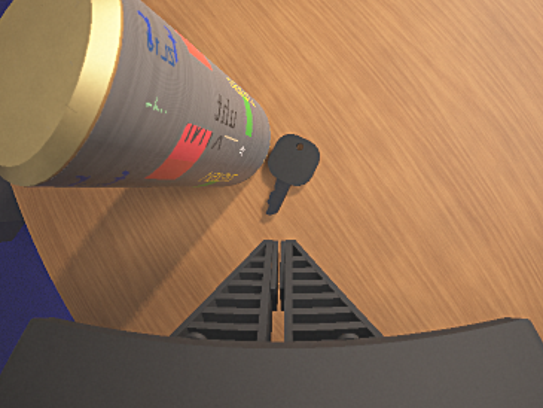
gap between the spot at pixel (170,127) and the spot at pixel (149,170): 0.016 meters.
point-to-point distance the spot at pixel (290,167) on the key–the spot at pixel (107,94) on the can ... 0.14 meters
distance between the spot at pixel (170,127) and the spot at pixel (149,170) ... 0.016 meters
